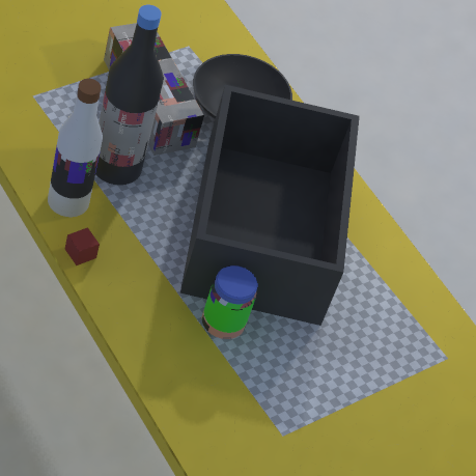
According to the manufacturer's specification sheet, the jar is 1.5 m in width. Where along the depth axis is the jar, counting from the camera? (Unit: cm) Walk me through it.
1.5 m can't be right, so I'll go by the picture.
Real span ≈ 6.0 cm
Edge pixels: (208, 295), (251, 309)
Apparent span = √((251 - 208)² + (309 - 295)²) = 45 px
Focal length ≈ 1510 px
Distance = focal length · real span / apparent span = 1510 · 6.0 / 45 = 201.3 cm
